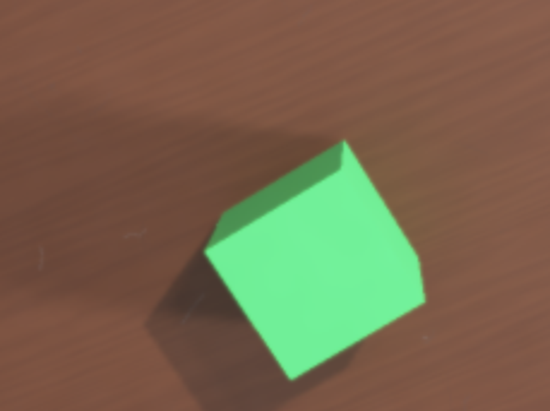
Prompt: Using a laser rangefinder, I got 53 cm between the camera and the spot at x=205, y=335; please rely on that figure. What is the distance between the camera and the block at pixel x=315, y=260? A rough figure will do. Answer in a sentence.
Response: The camera is 45 cm from the block at pixel x=315, y=260.

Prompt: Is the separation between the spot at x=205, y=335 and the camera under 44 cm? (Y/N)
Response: N

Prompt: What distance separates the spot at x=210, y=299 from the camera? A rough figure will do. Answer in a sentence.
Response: That's 53 cm.

